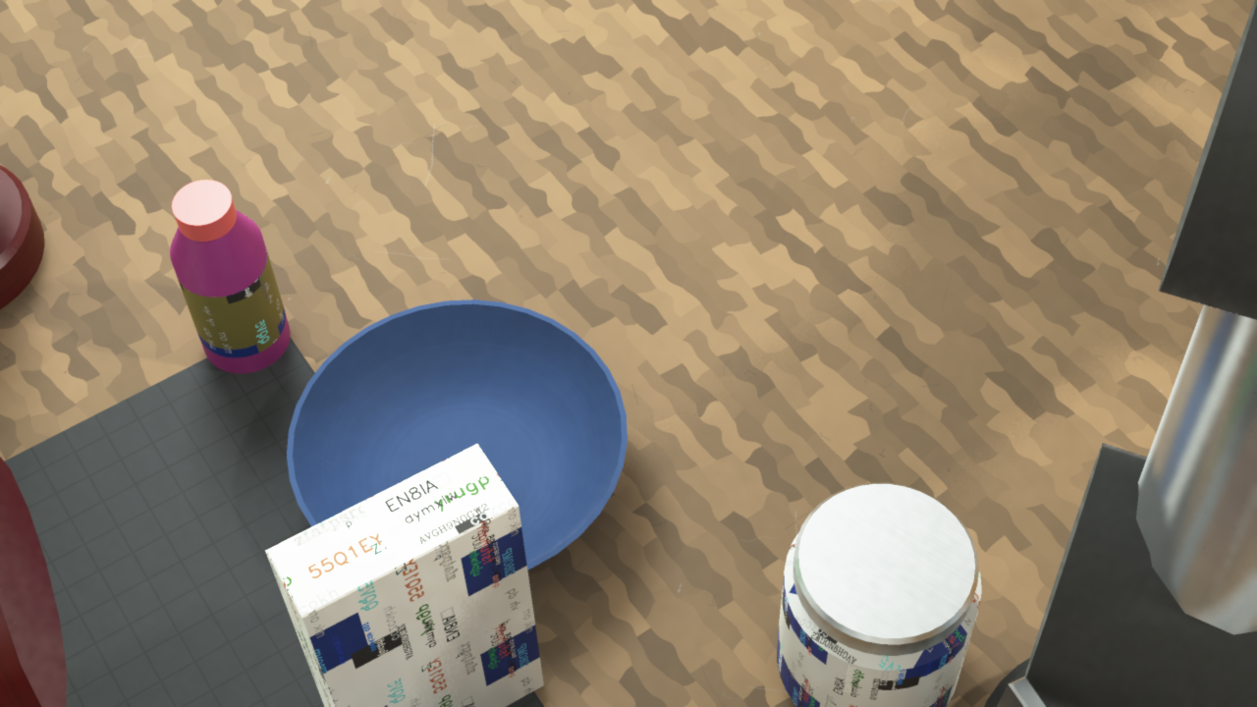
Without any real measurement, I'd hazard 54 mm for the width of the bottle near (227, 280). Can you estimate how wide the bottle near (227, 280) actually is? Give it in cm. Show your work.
Depth: about 94.2 cm
Edges: (182, 290), (270, 261)
Span in the image = sqrt((270 - 182)^2 + (290 - 261)^2) = 93 px
Focal length: about 1800 px
Actual span = depth * span in the image / focal length = 94.2 * 93 / 1800 = 4.9 cm
